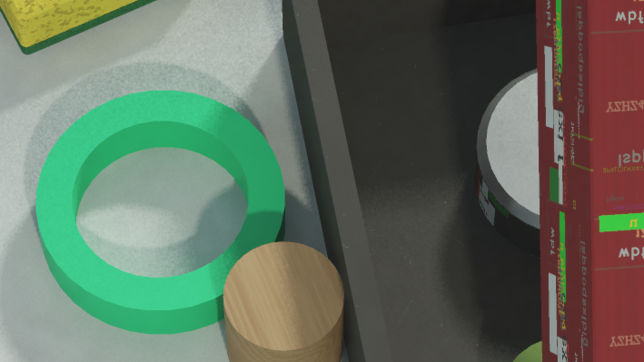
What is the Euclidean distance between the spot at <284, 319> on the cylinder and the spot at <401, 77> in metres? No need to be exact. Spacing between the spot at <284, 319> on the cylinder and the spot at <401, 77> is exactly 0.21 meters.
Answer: 0.21 meters
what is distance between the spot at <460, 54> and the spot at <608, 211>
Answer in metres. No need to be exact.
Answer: approx. 0.37 meters
